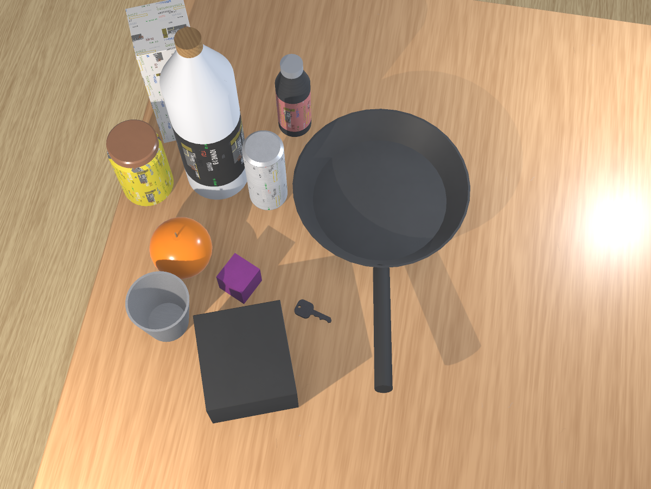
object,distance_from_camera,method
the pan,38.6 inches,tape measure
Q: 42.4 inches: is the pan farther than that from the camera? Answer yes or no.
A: No
